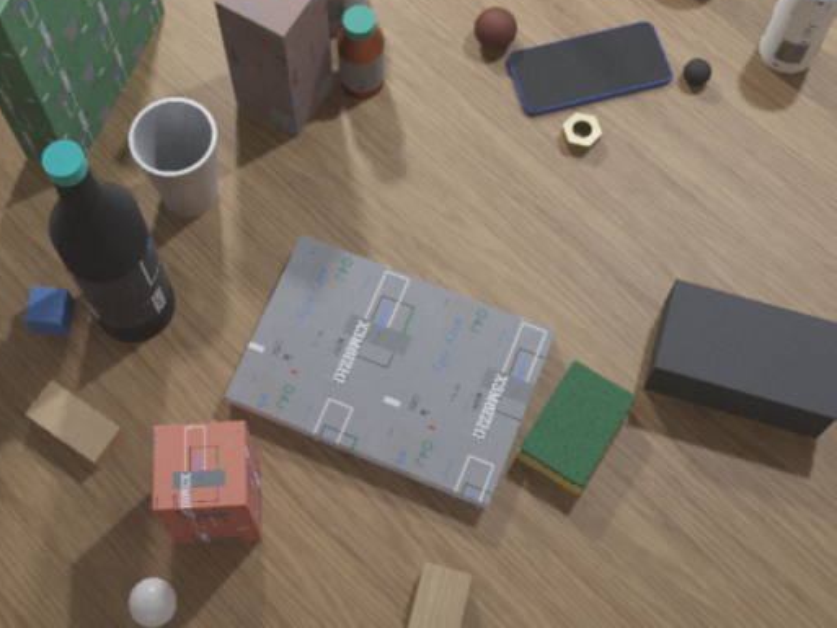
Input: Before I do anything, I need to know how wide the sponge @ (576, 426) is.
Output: 62 millimeters
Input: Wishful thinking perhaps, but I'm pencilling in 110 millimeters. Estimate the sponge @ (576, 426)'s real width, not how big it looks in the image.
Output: 62 millimeters
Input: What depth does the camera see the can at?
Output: 1241 millimeters
